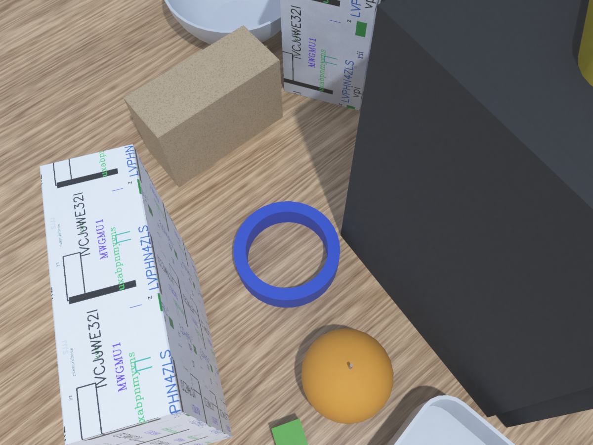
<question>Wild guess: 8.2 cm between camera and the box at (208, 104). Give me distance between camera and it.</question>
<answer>~48 cm</answer>
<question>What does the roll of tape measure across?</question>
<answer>~9.7 cm</answer>
